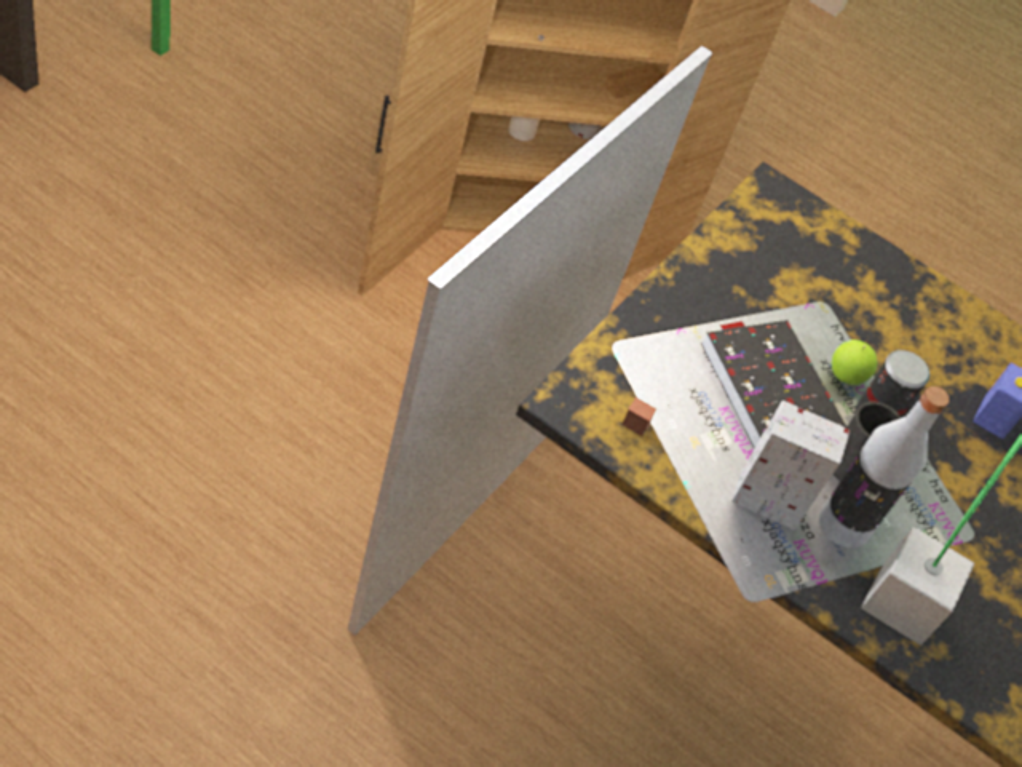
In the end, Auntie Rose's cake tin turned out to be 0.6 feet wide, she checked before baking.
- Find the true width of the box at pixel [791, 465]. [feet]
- Probably around 0.3 feet.
